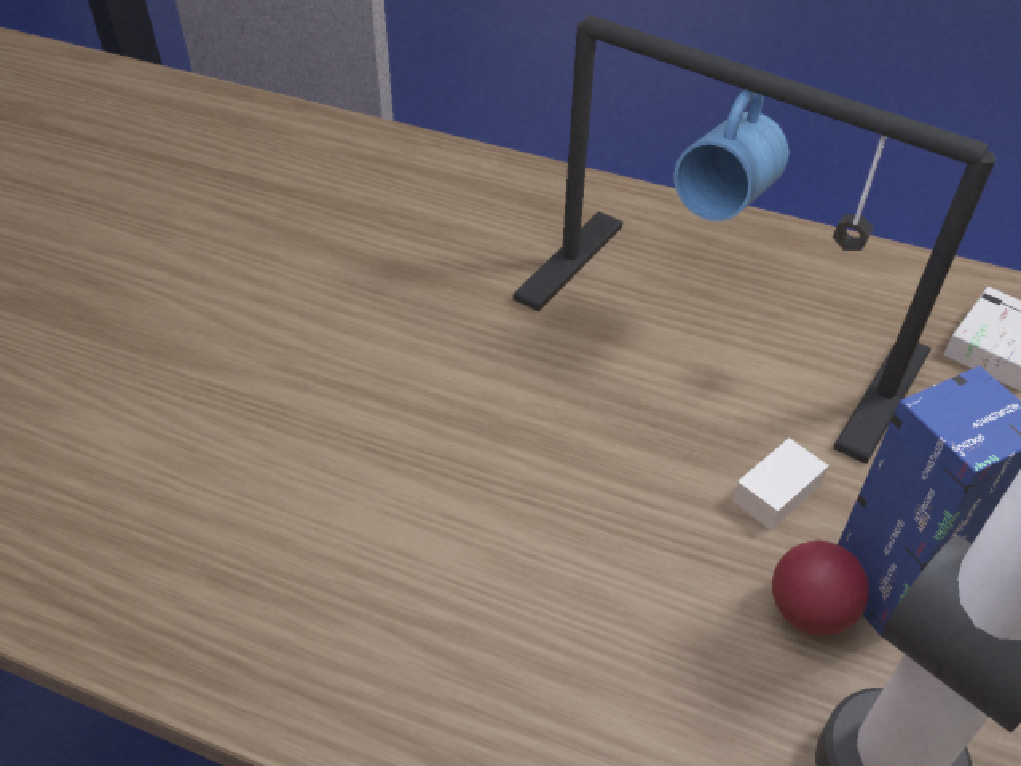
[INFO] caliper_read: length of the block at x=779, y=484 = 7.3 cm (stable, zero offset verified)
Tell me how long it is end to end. Based on your figure, 7.3 cm.
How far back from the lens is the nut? It's 85.6 cm away.
